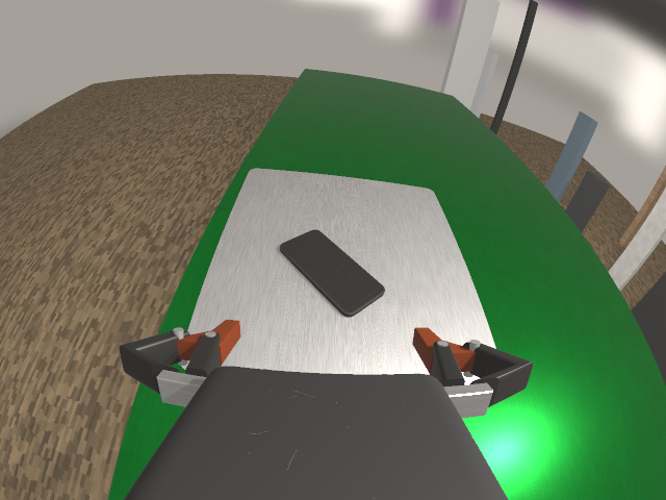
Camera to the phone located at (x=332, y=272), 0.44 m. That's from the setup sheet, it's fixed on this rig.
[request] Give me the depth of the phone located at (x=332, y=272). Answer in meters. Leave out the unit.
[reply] 0.44
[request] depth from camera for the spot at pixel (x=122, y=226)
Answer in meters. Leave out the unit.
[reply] 1.567
